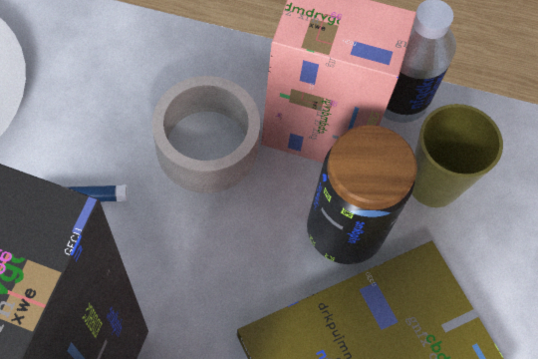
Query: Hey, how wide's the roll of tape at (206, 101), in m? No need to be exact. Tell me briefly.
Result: Approximately 0.09 m.
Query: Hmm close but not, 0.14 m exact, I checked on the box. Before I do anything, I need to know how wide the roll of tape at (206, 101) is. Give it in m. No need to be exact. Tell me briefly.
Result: 0.14 m
